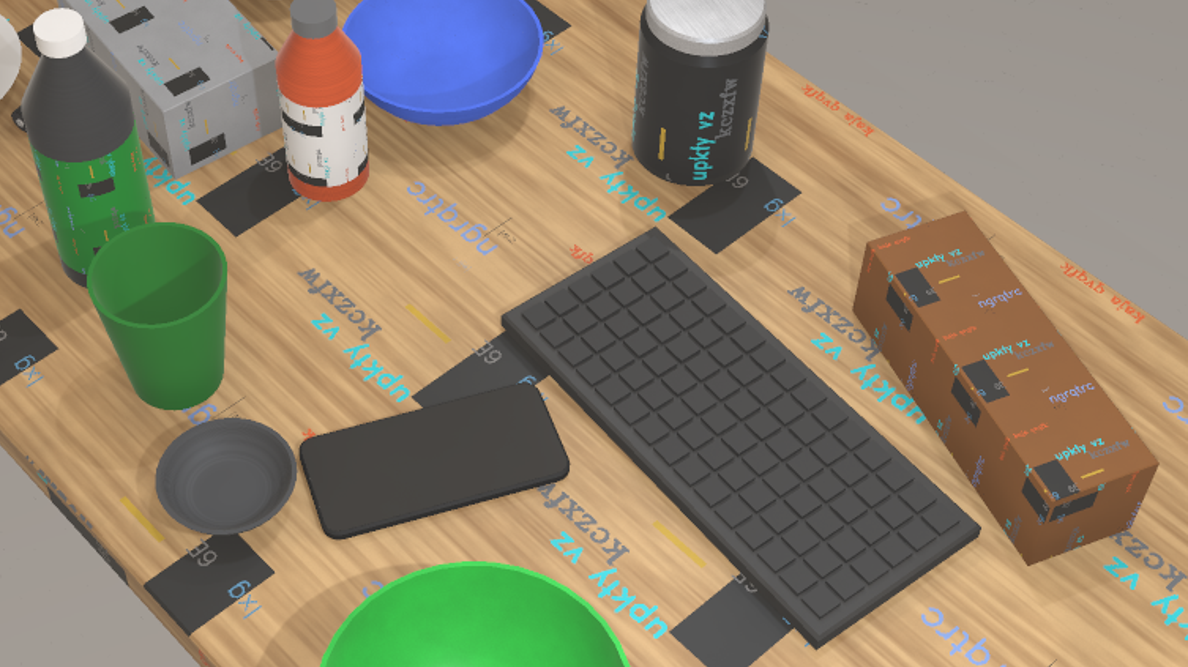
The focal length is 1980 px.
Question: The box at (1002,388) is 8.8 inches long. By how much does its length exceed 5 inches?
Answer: 3.8 inches

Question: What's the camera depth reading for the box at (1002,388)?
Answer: 46 inches

